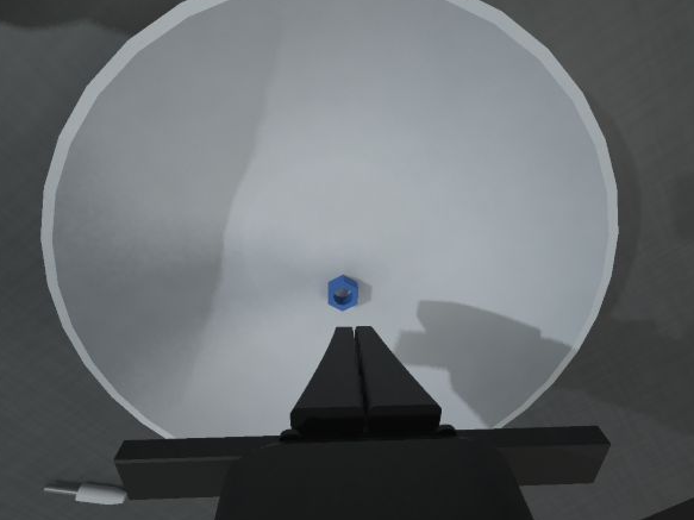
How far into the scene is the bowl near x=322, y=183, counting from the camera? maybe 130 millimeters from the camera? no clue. 152 millimeters
